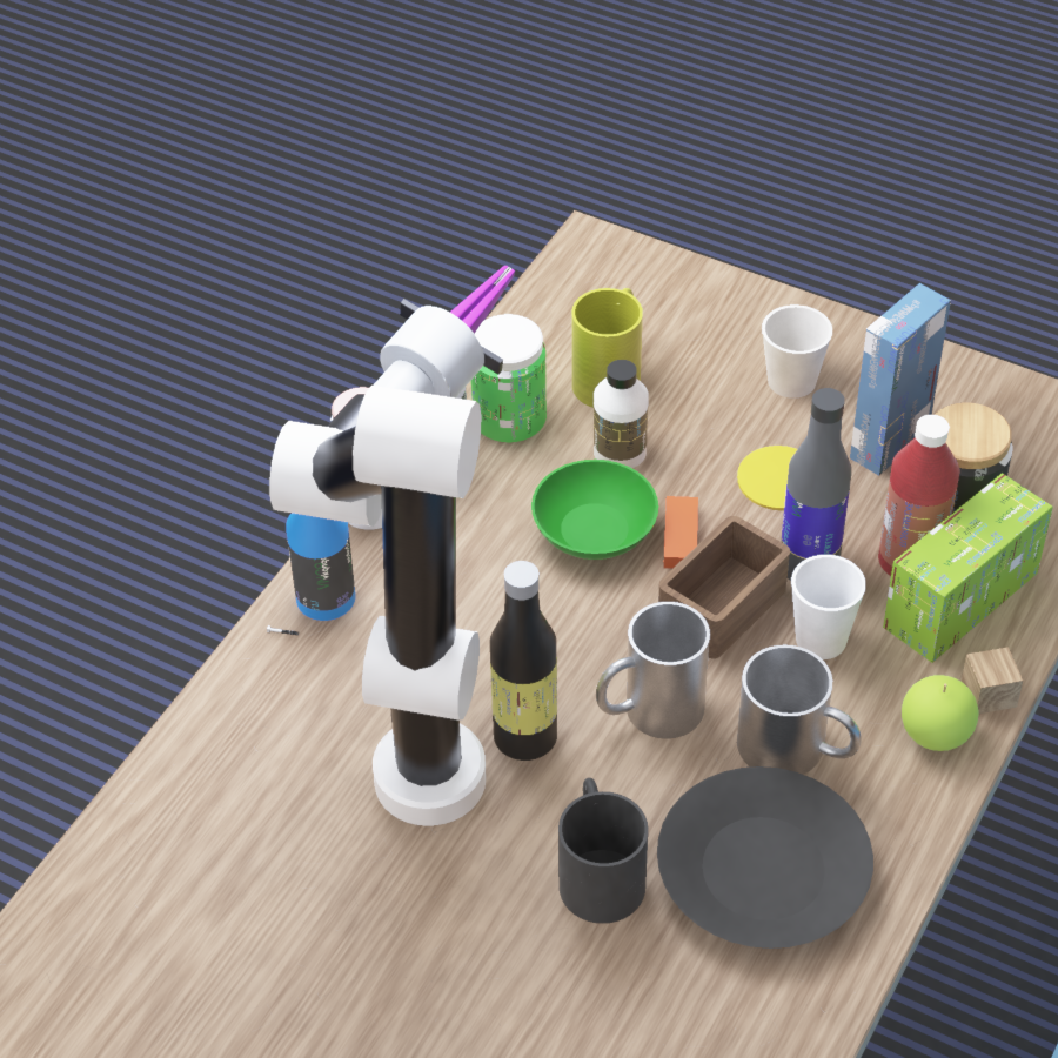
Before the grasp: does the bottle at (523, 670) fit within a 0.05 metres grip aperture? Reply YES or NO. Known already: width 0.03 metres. YES
